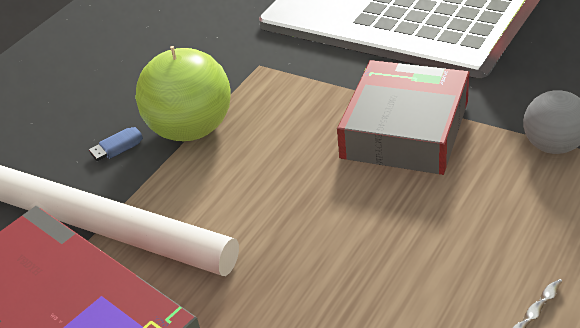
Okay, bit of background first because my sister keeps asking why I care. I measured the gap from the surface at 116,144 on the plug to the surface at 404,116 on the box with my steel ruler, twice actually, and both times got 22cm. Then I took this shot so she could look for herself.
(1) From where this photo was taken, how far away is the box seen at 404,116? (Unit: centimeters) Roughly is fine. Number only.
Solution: 59
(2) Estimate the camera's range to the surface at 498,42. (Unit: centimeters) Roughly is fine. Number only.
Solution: 63
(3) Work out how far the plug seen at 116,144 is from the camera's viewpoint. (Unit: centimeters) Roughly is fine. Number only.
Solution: 63
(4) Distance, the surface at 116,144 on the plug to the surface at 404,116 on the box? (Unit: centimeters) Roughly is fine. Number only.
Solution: 22
